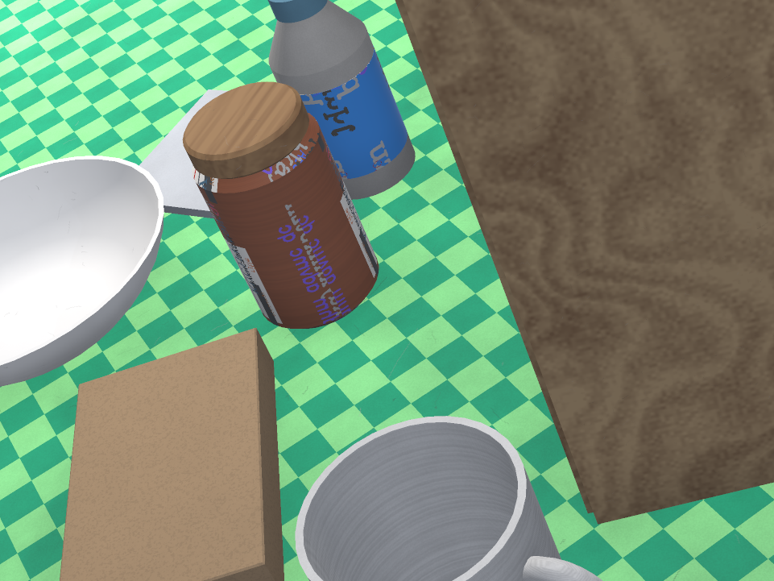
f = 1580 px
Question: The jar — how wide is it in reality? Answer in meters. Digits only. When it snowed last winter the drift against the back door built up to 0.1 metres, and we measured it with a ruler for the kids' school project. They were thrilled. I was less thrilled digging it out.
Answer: 0.064

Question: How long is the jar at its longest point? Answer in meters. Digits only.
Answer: 0.128

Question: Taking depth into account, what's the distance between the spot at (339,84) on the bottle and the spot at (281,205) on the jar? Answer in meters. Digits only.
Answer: 0.109

